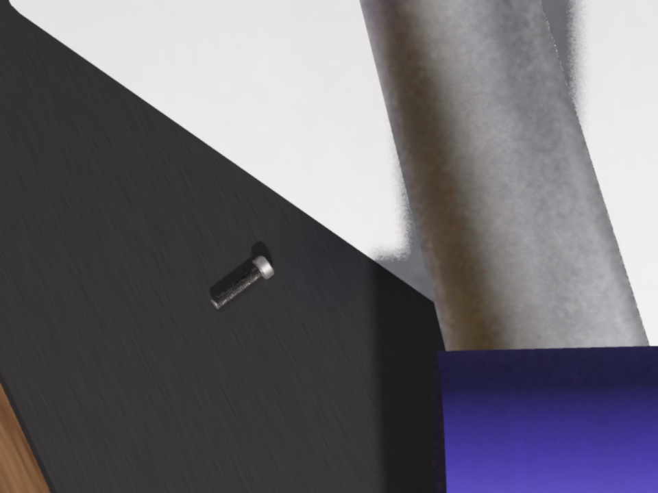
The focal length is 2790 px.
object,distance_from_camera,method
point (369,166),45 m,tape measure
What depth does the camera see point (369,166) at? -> It looks closer to 44.9 in, so I'd double-check that 45 m.
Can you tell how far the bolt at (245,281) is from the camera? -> 44.1 in
